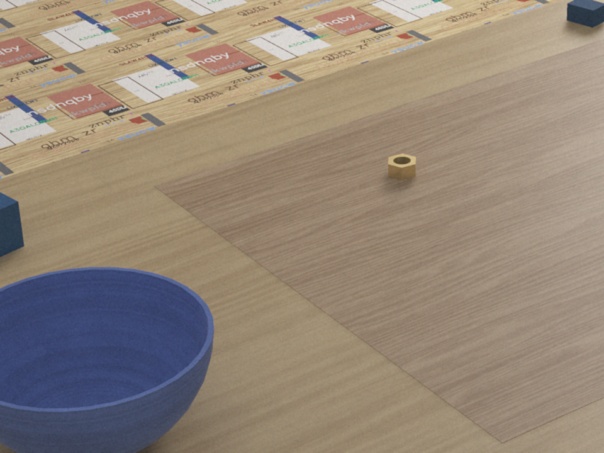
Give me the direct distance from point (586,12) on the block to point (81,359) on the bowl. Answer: Approximately 628 millimeters.
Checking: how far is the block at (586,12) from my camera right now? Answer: Approximately 1454 millimeters.
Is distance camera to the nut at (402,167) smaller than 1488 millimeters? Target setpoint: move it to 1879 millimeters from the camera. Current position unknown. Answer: Yes.
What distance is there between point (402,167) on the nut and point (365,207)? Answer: Approximately 49 millimeters.
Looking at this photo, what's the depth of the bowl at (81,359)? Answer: Approximately 1010 millimeters.
